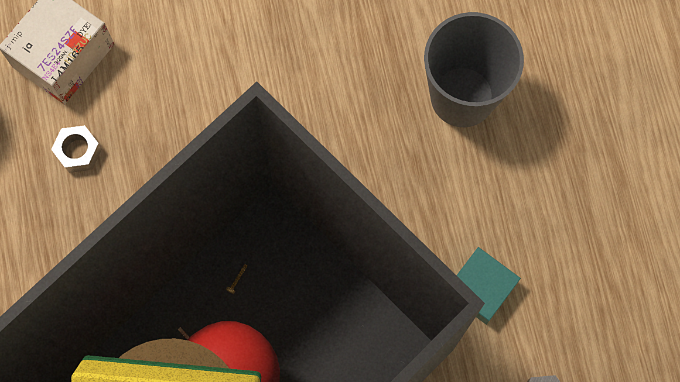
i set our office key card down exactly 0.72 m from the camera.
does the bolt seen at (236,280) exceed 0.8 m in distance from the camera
yep
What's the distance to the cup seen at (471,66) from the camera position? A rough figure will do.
Depth: 1.04 m.
